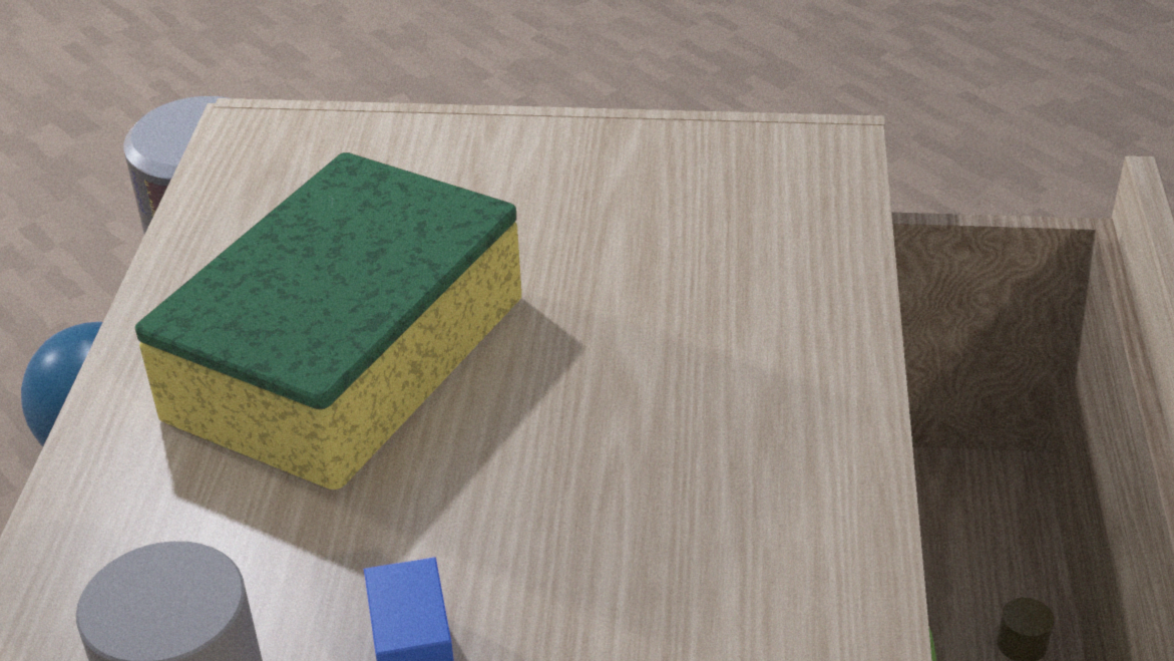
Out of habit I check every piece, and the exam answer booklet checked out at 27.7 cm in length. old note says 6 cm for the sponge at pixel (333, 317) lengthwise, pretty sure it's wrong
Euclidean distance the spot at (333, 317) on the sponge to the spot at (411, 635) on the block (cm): 12.1
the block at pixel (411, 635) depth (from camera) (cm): 43.9
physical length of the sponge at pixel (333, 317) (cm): 11.9
